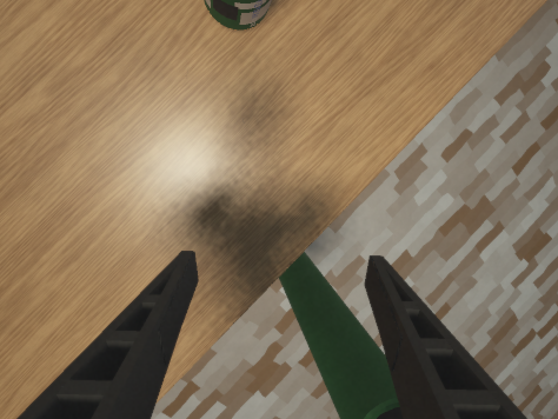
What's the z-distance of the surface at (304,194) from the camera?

28.1 centimeters

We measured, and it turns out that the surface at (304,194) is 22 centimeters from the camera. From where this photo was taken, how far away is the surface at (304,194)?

22 centimeters

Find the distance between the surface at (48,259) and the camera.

19.8 centimeters

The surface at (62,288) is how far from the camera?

20.3 centimeters

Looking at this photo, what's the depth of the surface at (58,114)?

18.1 centimeters

